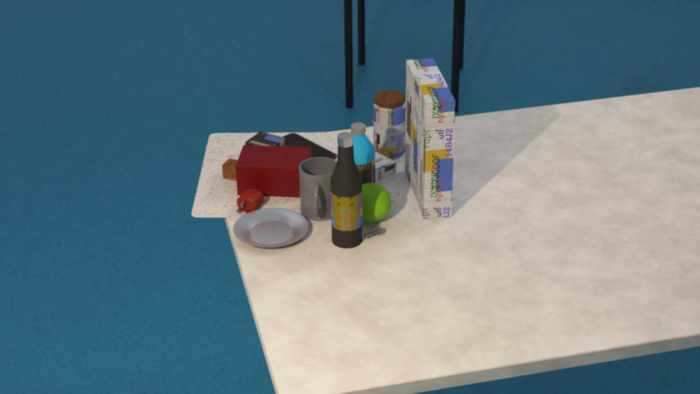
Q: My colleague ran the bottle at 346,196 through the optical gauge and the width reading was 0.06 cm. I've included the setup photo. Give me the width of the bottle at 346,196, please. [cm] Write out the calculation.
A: 0.06 cm can't be right, so I'll go by the picture.
Distance from the camera ≈ 233.3 cm
Opposite edges: (331, 190), (361, 189)
Size in the image = √((361 - 331)² + (190 - 189)²) = 30 px
Focal length ≈ 1230 px
Actual size = distance from the camera · size in the image / focal length = 233.3 · 30 / 1230 = 5.7 cm
